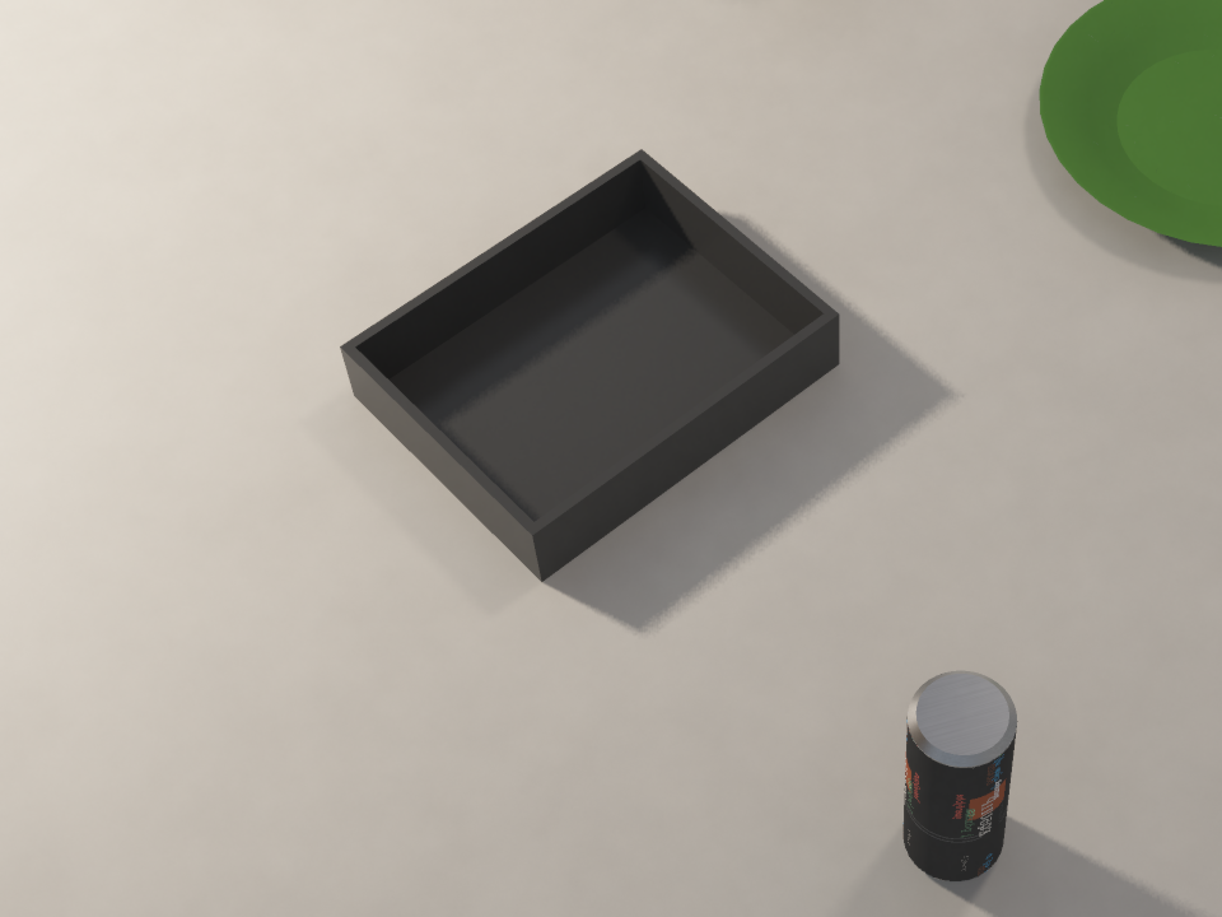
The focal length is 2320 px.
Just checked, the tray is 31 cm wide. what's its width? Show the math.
True span = 31.0 cm, as given
So the width is 31.0 cm.
